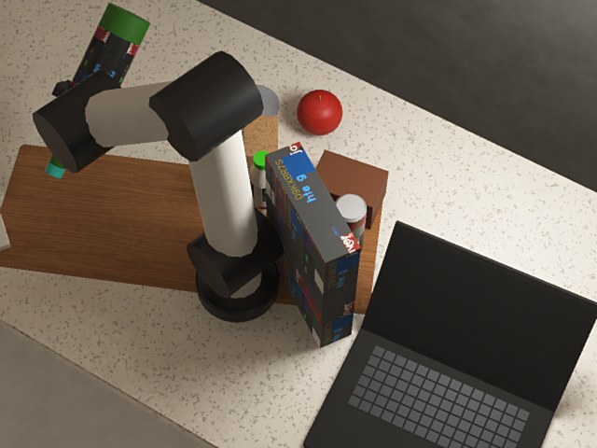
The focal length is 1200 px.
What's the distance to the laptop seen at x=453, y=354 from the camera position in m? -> 1.91 metres
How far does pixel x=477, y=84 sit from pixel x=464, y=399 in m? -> 0.69 metres
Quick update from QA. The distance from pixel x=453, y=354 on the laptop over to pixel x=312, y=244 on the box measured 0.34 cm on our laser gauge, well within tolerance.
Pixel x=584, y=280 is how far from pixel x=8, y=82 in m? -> 1.09 metres
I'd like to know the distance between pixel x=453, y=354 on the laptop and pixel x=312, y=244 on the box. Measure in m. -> I think there's been a mix-up: it looks like 0.34 metres, not 0.34 cm.
